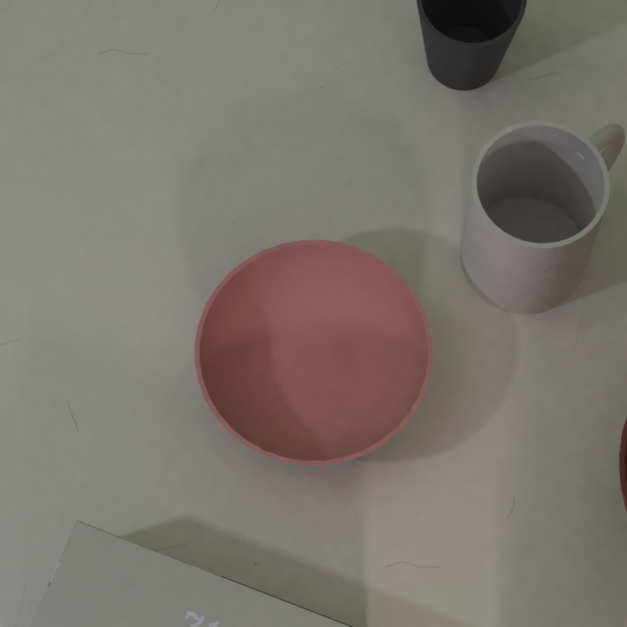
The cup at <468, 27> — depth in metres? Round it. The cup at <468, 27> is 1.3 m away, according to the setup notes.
1.3 m

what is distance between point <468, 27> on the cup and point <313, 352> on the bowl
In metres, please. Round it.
0.2 m

